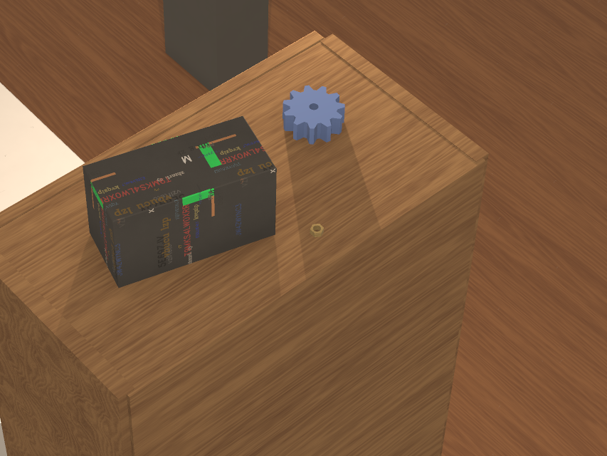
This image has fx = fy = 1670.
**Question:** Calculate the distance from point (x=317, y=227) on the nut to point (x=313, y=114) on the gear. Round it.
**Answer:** approximately 0.1 meters

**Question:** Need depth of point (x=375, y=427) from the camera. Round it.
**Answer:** approximately 1.6 meters

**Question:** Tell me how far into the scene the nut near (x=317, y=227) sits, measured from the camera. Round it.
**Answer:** approximately 1.3 meters

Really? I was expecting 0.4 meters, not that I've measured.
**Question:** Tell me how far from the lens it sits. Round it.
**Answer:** approximately 1.3 meters

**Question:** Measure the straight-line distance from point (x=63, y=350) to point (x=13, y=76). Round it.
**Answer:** approximately 2.4 meters

